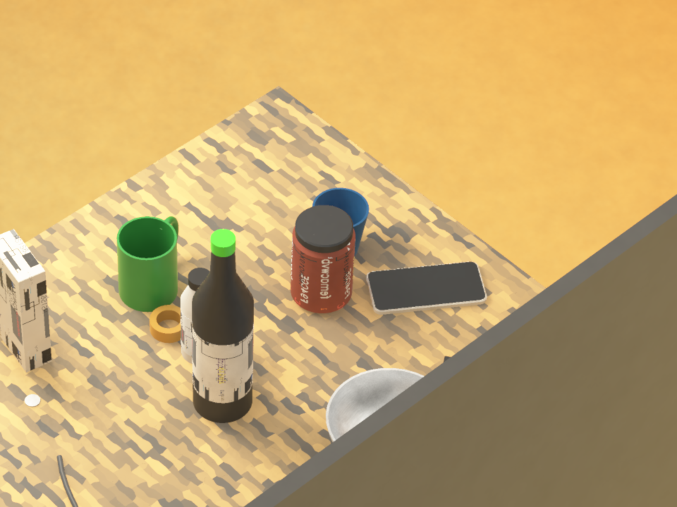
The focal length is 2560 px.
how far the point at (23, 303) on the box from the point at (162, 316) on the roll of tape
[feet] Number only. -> 0.7
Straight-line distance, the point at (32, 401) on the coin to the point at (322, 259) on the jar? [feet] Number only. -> 1.3
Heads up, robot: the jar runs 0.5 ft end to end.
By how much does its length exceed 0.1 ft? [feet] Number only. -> 0.4
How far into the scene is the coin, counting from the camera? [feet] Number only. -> 11.1
